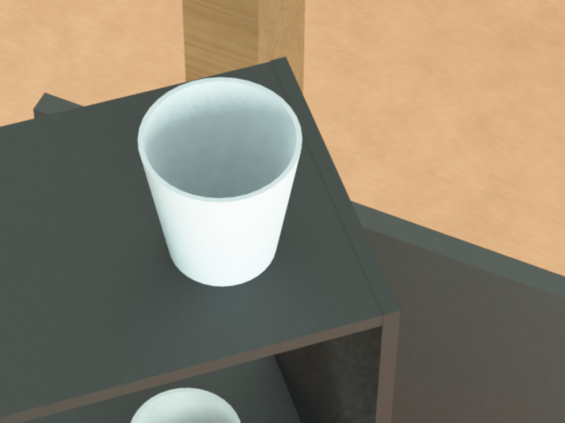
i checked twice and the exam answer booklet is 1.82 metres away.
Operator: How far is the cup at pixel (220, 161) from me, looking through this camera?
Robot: 1.28 metres or so.
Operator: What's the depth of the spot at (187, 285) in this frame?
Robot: Close to 1.27 metres.
